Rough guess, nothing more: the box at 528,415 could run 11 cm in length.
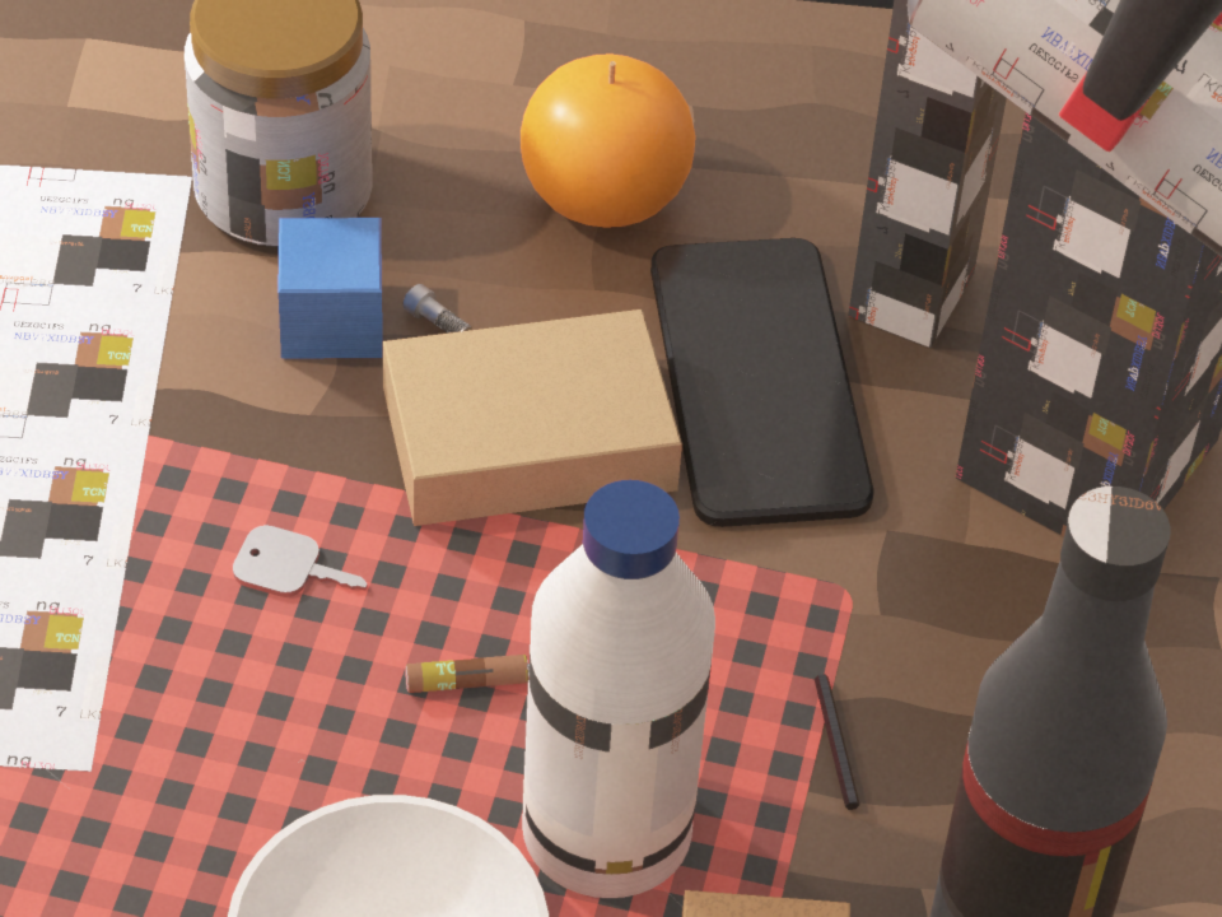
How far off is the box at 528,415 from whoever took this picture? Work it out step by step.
True size ~ 10.5 cm
Opposite edges: (393, 434), (667, 397)
Apparent size = sqrt((667 - 393)**2 + (434 - 397)**2) = 276 px
Focal length ~ 3380 px
Depth = focal length * true size / apparent size = 3380 * 10.5 / 276 = 128.6 cm
